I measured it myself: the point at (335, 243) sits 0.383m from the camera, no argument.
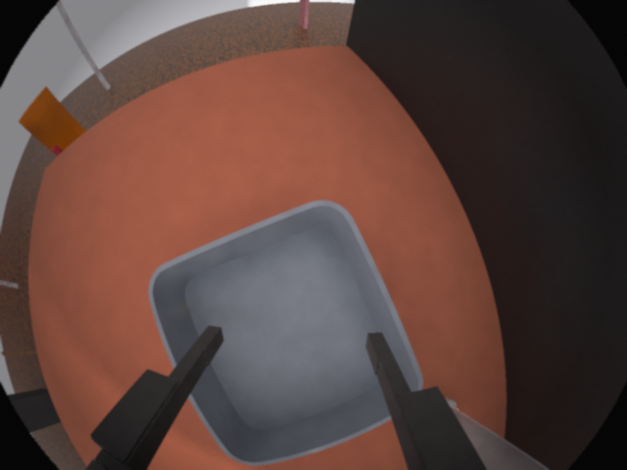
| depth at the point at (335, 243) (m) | 0.383 |
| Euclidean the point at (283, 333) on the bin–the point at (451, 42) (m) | 0.669 |
